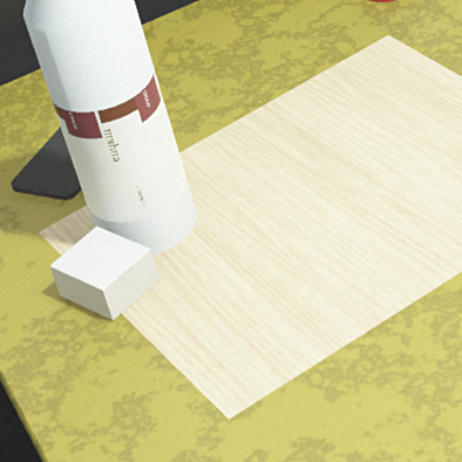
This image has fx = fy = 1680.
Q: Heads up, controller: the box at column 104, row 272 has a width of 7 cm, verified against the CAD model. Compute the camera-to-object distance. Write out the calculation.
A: True size = 7.0 cm (from the question)
Edge pixels: (73, 300), (136, 244)
Size in the image = √((136 − 73)² + (300 − 244)²) = 84 px
Distance from the camera = focal length × true size ÷ size in the image = 1680 × 7.0 ÷ 84 = 140.0 cm
